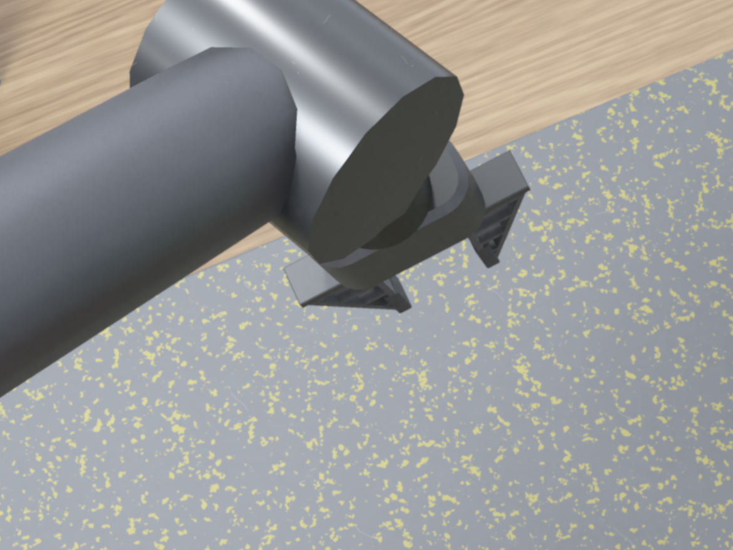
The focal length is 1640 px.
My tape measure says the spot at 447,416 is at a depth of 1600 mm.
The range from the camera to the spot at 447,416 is 1600 mm.
